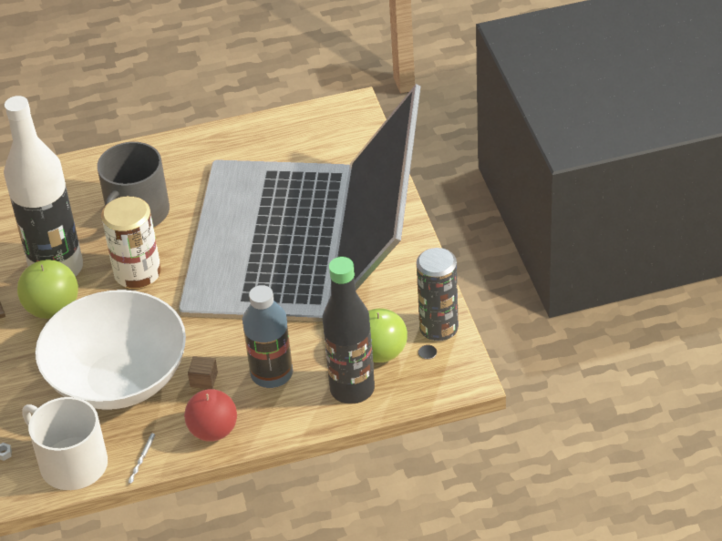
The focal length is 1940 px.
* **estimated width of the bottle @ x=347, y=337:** 0.2 ft.
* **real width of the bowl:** 0.6 ft.
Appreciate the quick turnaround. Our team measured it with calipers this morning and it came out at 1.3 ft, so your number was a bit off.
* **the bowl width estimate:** 1.3 ft.
